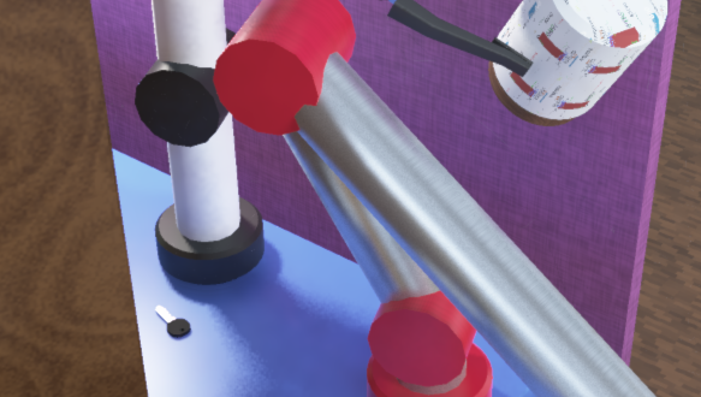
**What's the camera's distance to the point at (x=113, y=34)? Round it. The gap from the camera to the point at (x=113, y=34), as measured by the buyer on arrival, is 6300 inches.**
It looks closer to 57 inches, so I'd double-check that 6300 inches.

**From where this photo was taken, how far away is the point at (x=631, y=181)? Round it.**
Approximately 44 inches

